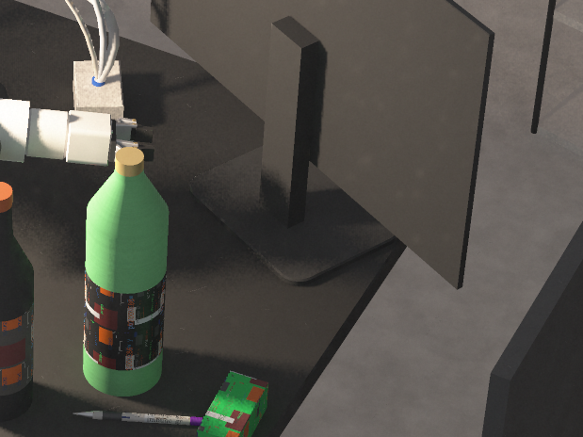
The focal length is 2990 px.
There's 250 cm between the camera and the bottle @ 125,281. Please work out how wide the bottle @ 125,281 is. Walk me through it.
Distance from the camera: about 250.0 cm (given)
Opposite edges: (85, 270), (166, 273)
Size in pixels = sqrt((166 - 85)^2 + (273 - 270)^2) = 81 px
Real size = distance from the camera * size in pixels / focal length = 250.0 * 81 / 2990 = 6.8 cm
